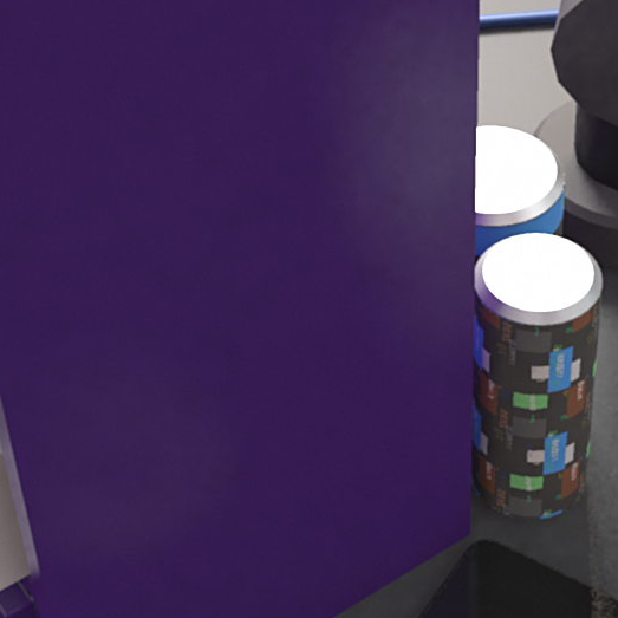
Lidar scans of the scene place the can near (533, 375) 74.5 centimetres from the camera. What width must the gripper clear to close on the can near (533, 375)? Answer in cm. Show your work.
Distance ≈ 74.5 cm (given)
Endpoints: (473, 374), (593, 379)
Apparent span = √((593 - 473)² + (379 - 374)²) = 120 px
Focal length ≈ 1900 px
Real span = distance · apparent span / focal length = 74.5 · 120 / 1900 = 4.7 cm
